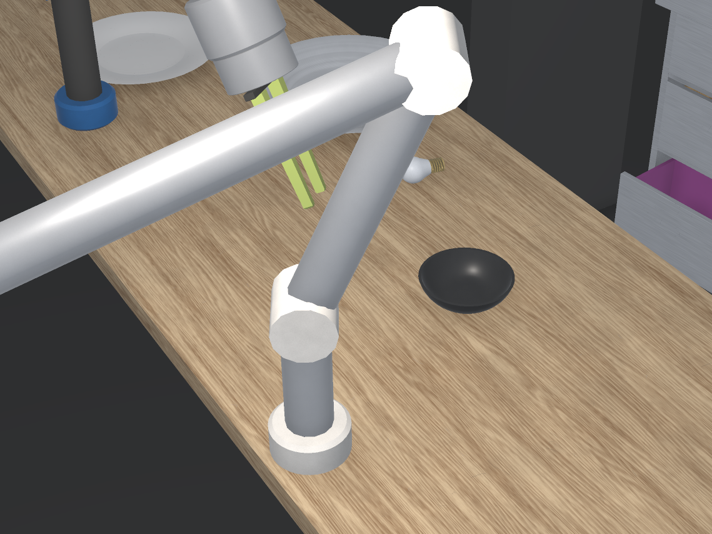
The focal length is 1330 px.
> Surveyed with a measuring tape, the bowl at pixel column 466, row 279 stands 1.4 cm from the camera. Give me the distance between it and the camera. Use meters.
That 1.4 cm doesn't fit this picture. I'd estimate 1.376 metres.
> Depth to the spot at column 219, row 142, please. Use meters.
roughly 0.899 metres
